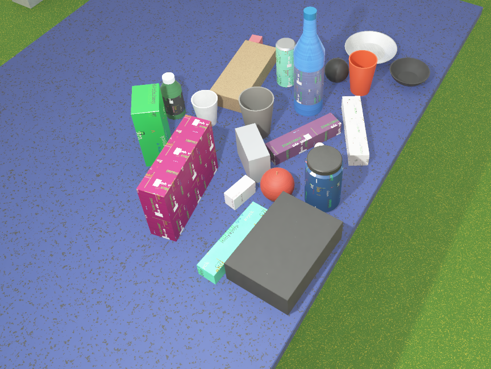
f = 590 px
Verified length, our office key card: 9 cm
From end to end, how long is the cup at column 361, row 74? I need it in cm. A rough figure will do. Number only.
12

